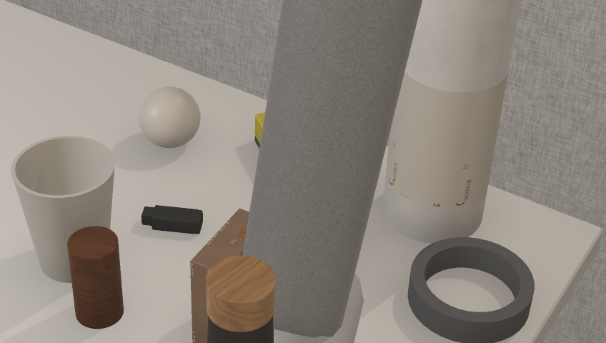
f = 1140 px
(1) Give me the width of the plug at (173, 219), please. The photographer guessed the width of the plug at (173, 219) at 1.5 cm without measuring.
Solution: 2.1 cm
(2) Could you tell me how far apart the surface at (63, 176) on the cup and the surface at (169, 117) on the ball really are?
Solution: 13.6 cm
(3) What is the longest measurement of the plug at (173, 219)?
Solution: 5.2 cm
